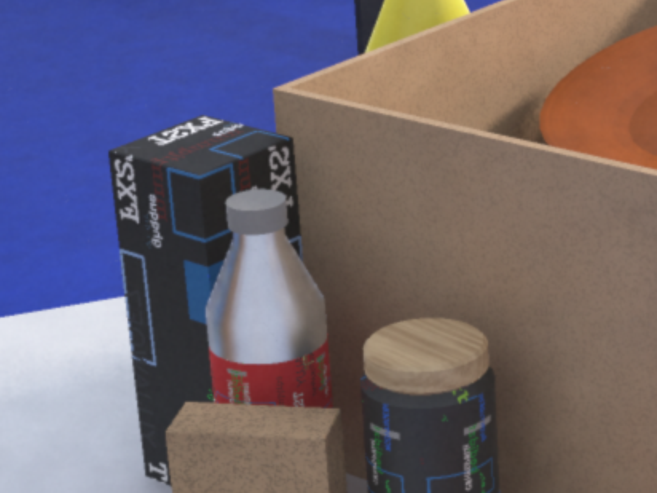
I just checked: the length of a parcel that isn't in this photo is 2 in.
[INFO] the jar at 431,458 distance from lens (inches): 42
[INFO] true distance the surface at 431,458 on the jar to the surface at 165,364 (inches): 8
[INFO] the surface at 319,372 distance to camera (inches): 44
